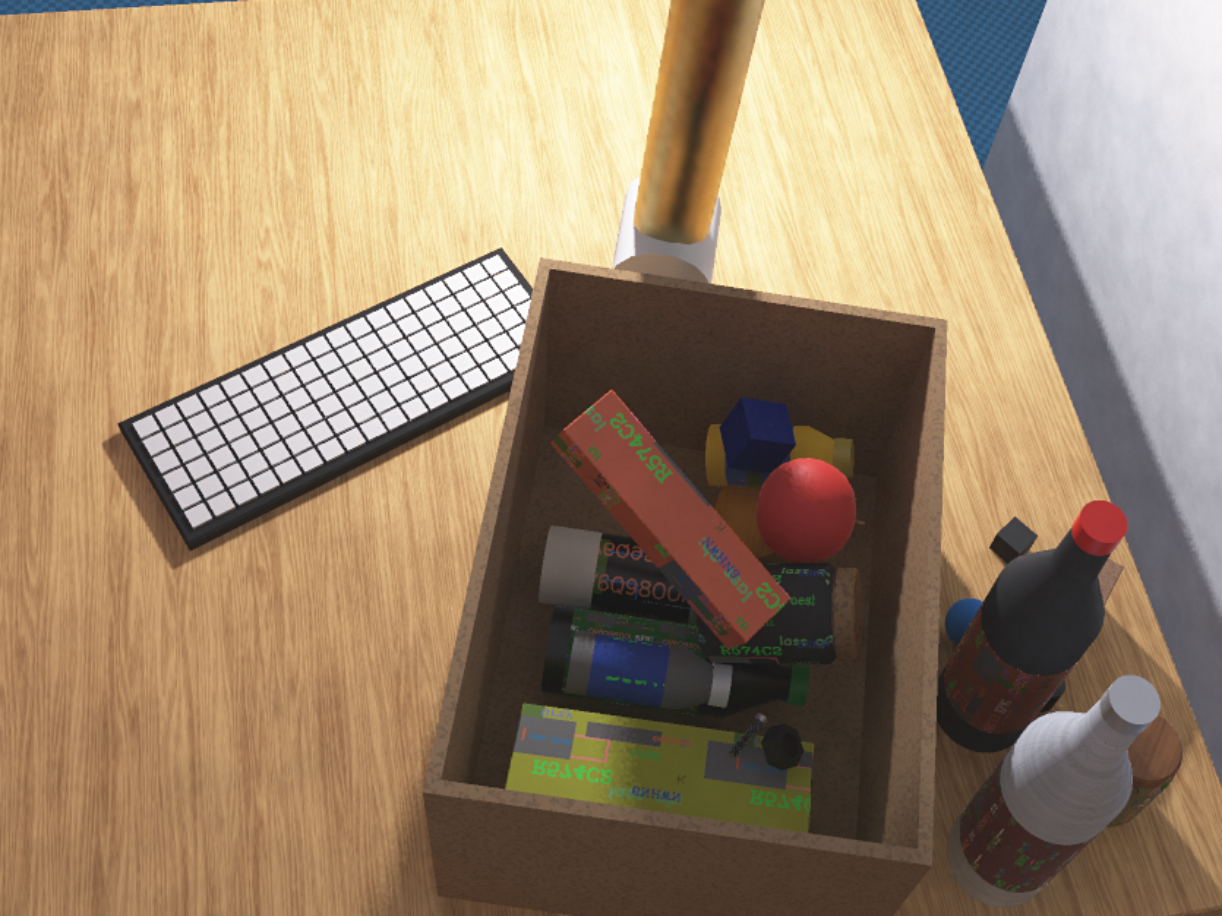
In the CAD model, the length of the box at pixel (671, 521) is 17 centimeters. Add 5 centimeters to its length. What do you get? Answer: 22 centimeters.
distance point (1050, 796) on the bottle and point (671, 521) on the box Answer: 27.3 centimeters.
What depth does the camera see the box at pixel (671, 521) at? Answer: 94.1 centimeters.
